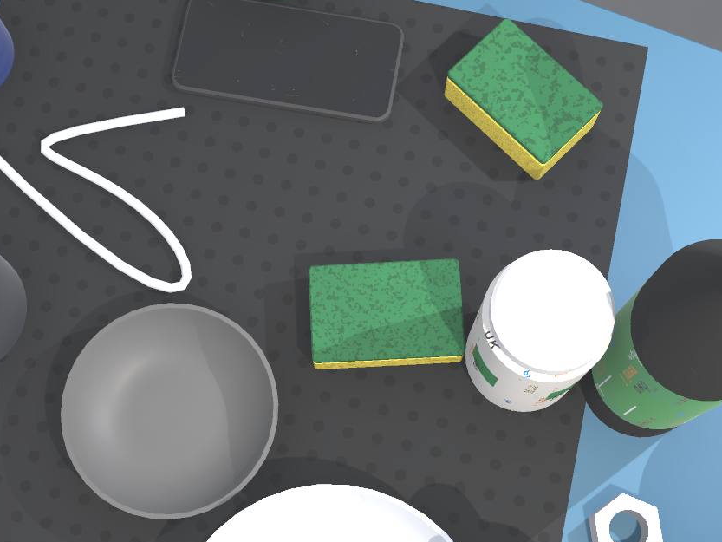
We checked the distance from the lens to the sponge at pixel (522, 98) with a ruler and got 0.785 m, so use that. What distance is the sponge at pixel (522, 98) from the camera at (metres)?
Depth: 0.785 m.

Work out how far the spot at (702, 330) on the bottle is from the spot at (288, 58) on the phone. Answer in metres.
I get 0.374 m.

